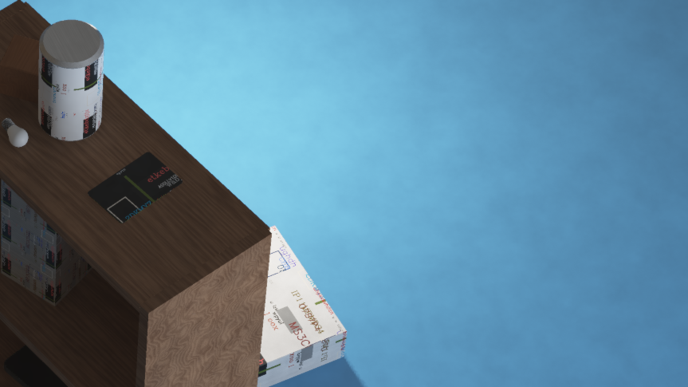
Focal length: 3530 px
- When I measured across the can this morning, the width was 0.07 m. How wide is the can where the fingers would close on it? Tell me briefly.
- 0.07 m, going by the figure you gave.
